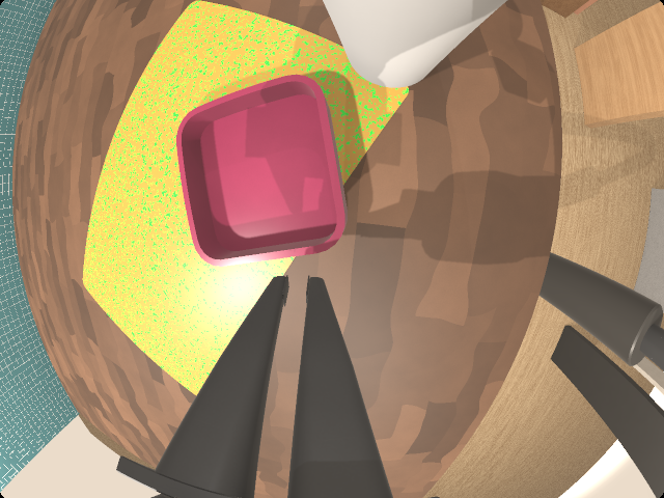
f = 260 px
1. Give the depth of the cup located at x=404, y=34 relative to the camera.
67 millimeters
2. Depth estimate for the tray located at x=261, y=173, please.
157 millimeters
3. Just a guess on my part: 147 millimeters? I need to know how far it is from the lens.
157 millimeters
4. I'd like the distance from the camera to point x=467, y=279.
161 millimeters
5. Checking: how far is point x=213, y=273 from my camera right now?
181 millimeters
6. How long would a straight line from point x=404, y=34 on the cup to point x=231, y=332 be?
220 millimeters
